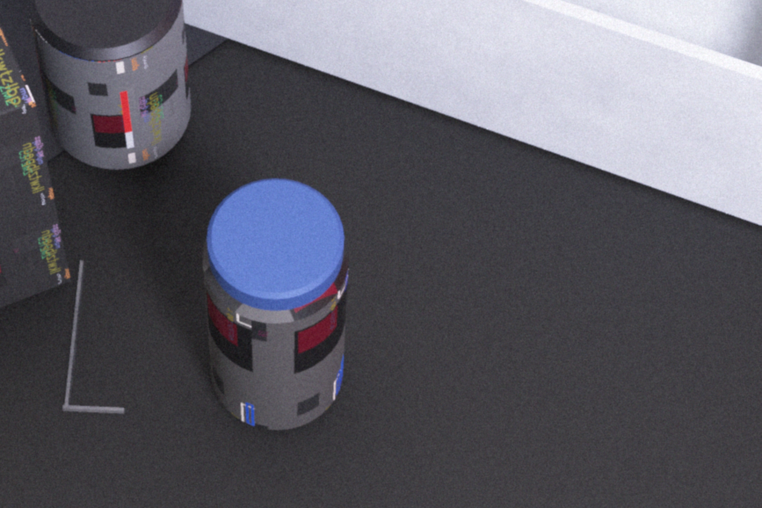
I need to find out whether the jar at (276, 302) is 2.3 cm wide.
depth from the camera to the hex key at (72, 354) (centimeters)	101.1
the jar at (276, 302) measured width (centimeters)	6.1
